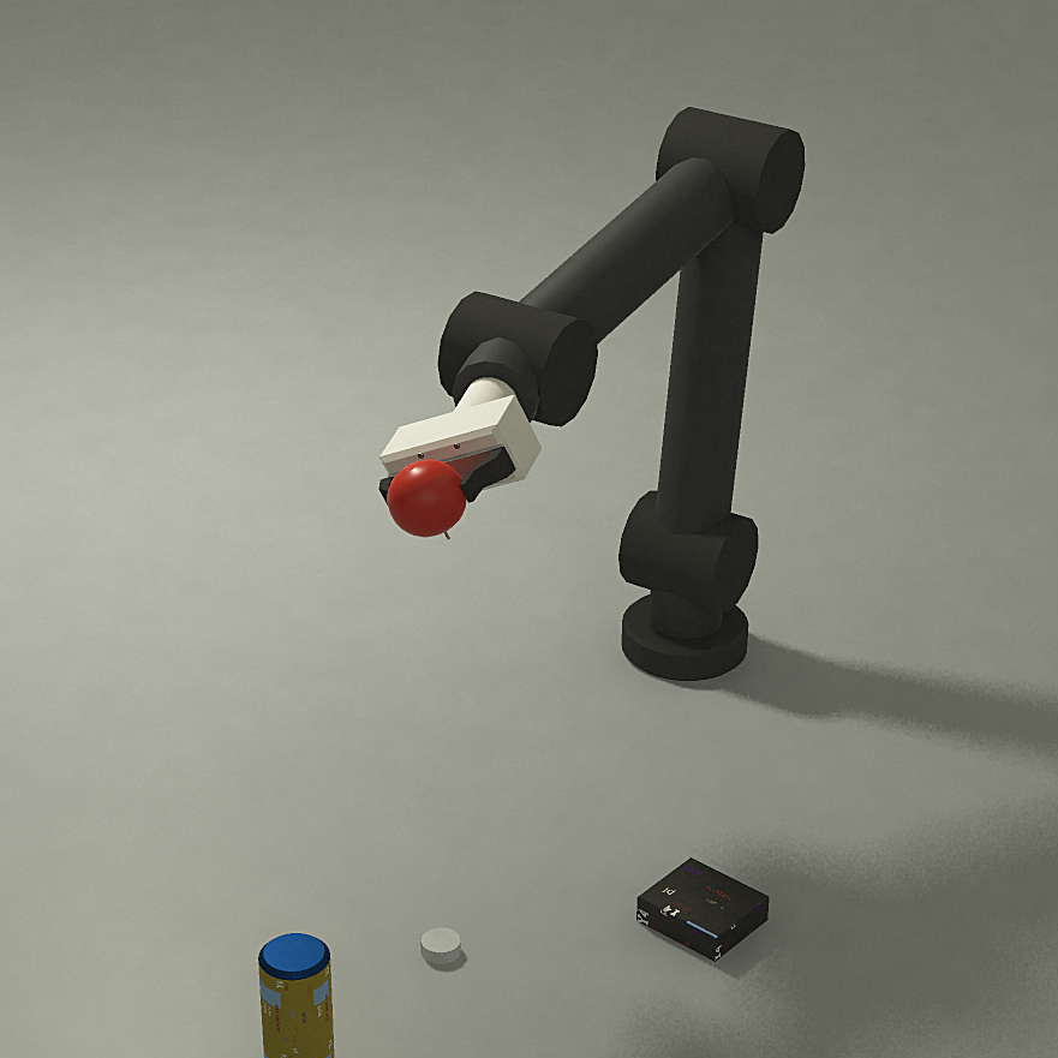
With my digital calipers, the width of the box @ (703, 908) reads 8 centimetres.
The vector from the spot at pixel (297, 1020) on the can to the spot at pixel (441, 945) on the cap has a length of 20 centimetres.
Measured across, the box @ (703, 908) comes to 8 centimetres.
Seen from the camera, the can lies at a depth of 164 centimetres.
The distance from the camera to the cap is 183 centimetres.
